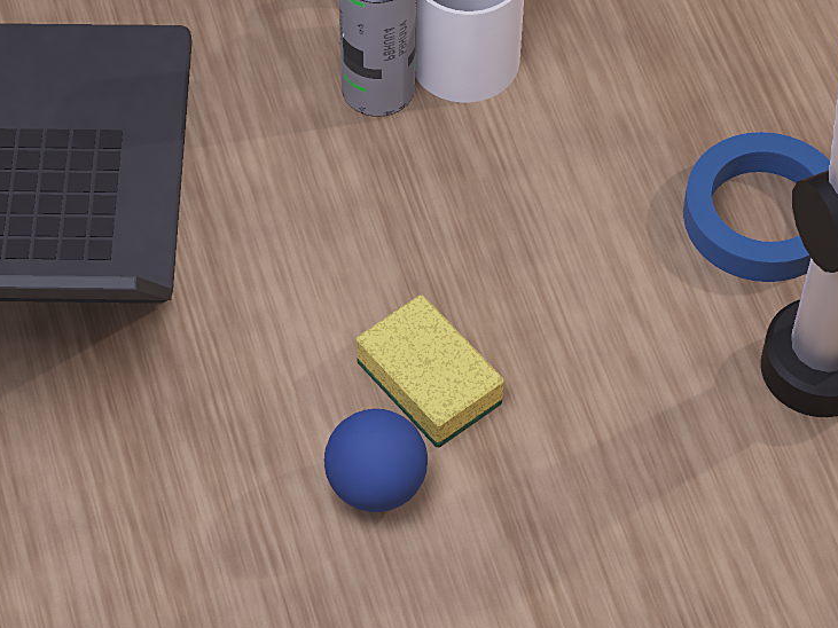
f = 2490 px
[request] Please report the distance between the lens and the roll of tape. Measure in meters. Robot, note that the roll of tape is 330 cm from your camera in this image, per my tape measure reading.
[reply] 3.3 metres.
